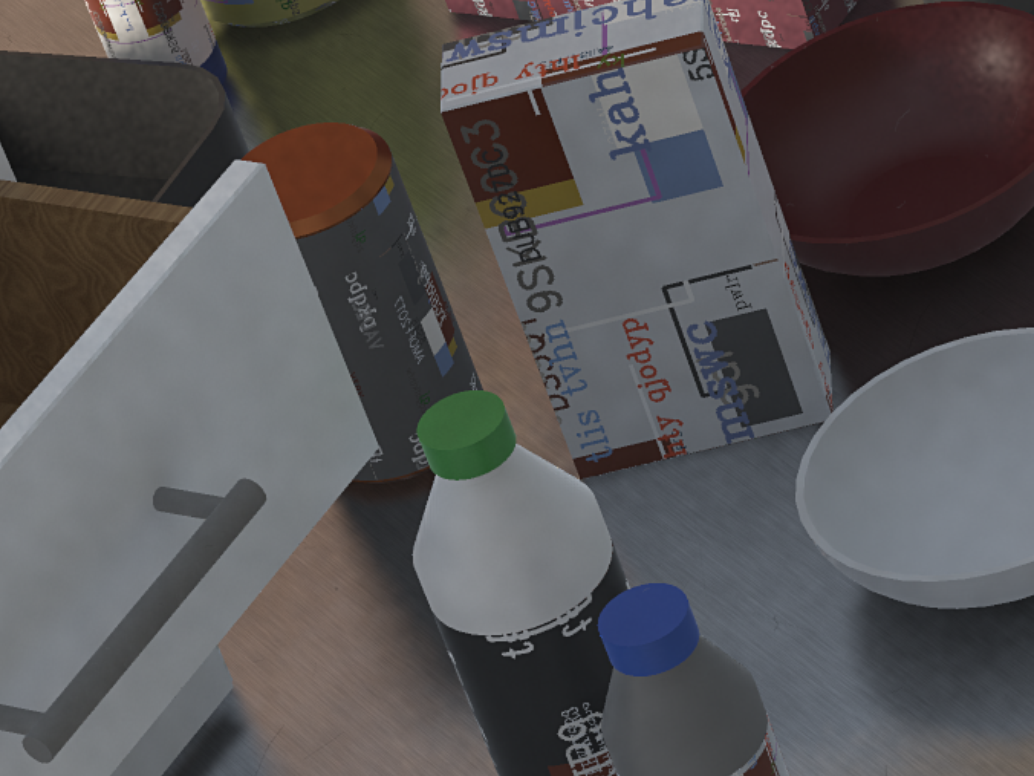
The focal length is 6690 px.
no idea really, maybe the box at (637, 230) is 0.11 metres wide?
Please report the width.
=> About 0.1 metres
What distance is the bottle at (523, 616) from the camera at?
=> About 2.19 metres
